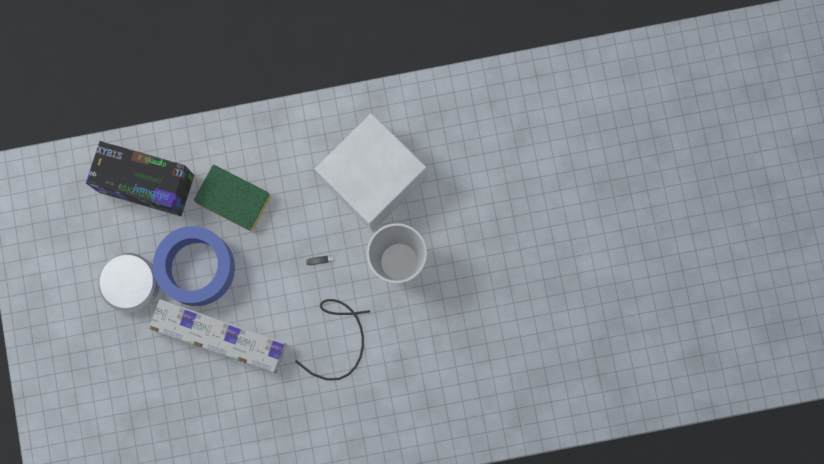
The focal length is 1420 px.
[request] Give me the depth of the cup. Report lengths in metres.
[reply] 2.08 m.
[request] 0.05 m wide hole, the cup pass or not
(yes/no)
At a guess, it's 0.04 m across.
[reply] No.
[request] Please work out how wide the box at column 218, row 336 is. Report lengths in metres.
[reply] 0.04 m.
